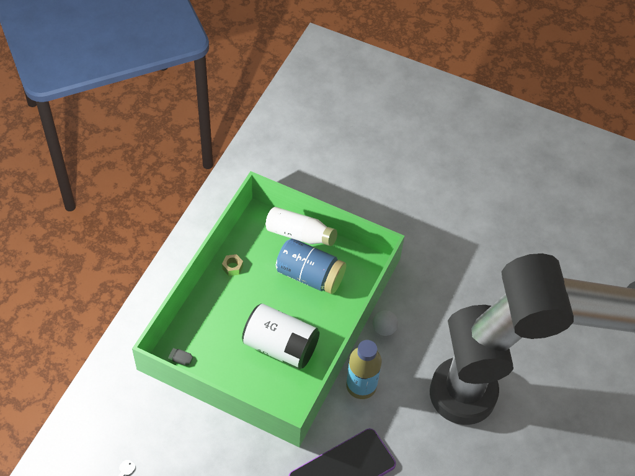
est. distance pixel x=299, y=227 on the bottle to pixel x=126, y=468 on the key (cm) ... 49
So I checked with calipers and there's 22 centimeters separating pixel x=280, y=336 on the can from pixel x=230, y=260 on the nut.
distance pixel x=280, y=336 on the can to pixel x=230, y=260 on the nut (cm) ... 22
